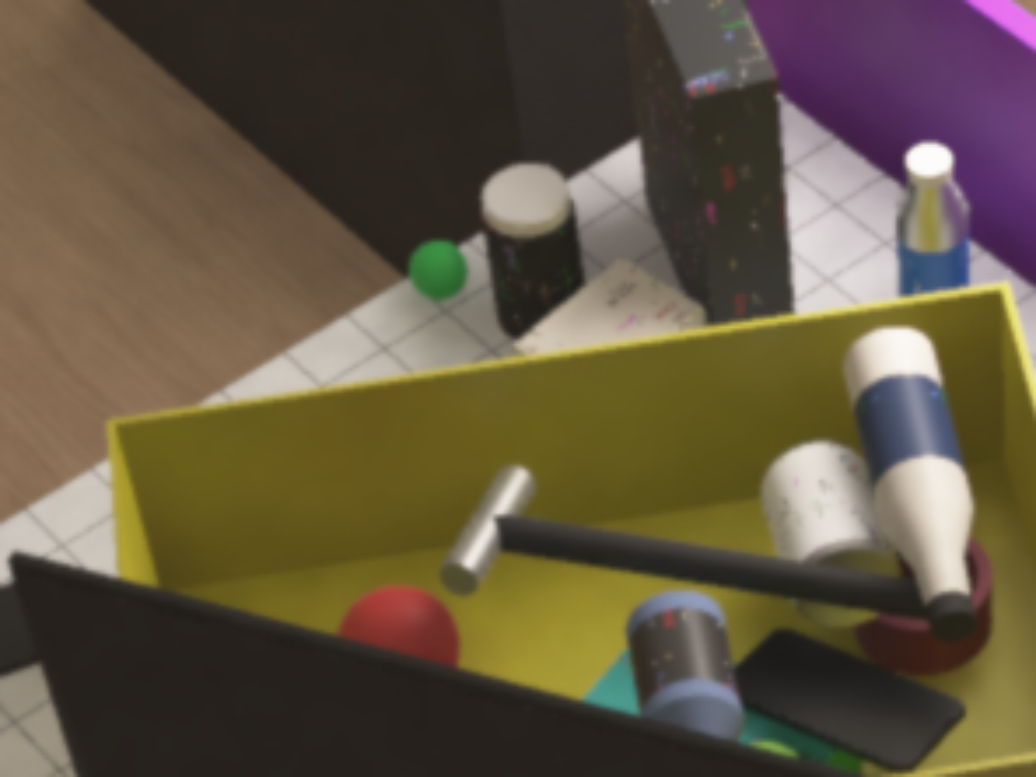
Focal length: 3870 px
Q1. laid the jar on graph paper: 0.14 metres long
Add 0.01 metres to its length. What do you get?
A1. 0.15 metres

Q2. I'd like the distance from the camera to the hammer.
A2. About 3.19 metres

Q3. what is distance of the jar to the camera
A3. About 3.47 metres

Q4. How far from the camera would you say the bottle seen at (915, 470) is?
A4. About 3.14 metres

